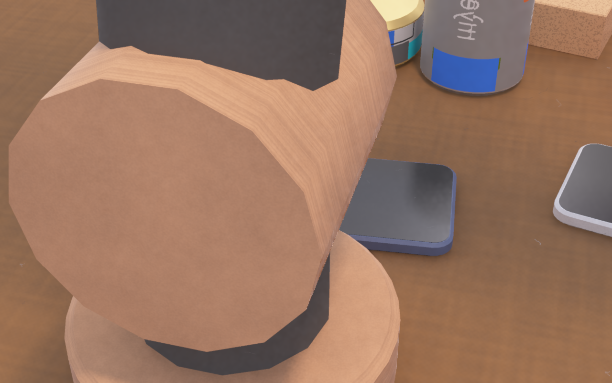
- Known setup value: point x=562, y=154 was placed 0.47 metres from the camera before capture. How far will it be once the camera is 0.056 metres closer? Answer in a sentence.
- It works out to 0.414 metres.
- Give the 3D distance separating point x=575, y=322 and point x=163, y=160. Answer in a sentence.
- Measured point to point, point x=575, y=322 and point x=163, y=160 are 0.207 metres apart.
